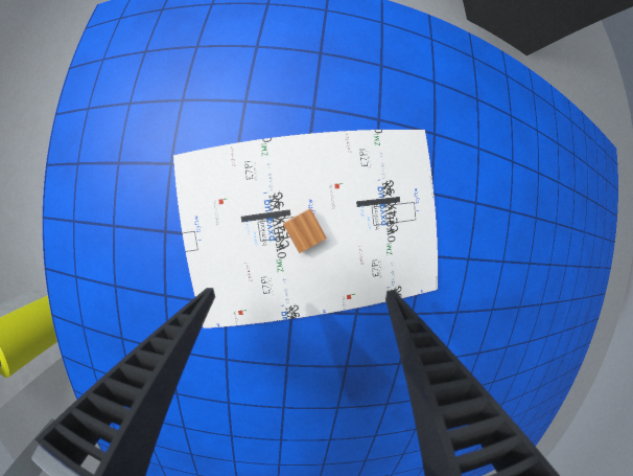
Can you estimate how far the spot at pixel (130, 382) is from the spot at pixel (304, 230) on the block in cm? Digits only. 13.2
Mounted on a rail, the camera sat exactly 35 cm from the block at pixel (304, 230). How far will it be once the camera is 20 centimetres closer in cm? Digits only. 15
